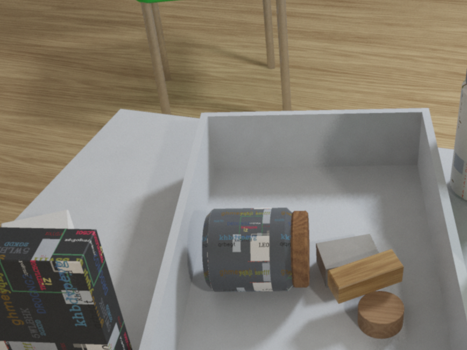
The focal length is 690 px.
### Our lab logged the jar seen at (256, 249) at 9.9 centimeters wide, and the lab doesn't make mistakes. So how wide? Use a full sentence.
Measured across, the jar seen at (256, 249) comes to 9.9 centimeters.

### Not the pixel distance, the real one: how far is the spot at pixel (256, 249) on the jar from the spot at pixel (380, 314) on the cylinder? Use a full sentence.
The direct distance between the spot at pixel (256, 249) on the jar and the spot at pixel (380, 314) on the cylinder works out to 12.8 centimeters.

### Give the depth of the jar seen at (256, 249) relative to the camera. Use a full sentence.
The camera sees the jar seen at (256, 249) at a depth of 63.2 centimeters.

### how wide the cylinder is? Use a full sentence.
The width across the cylinder works out to 4.1 centimeters.

